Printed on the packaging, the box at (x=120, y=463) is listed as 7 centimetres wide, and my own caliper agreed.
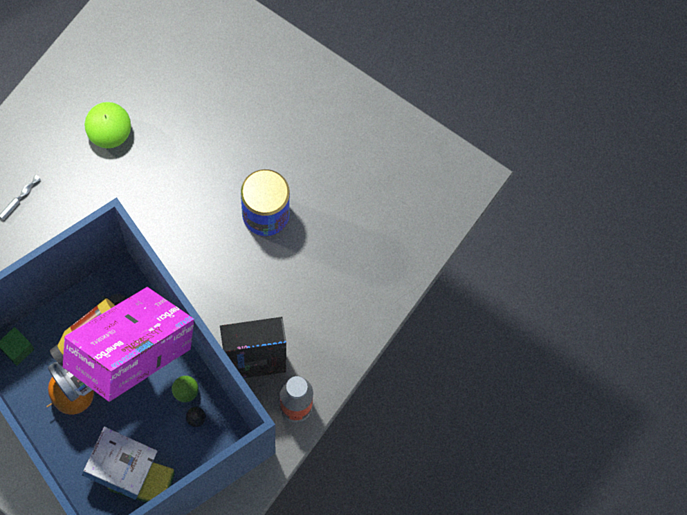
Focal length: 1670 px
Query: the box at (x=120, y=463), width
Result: 7 centimetres
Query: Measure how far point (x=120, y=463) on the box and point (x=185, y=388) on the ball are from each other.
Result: 12 centimetres
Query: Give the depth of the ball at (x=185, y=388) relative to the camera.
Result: 206 centimetres
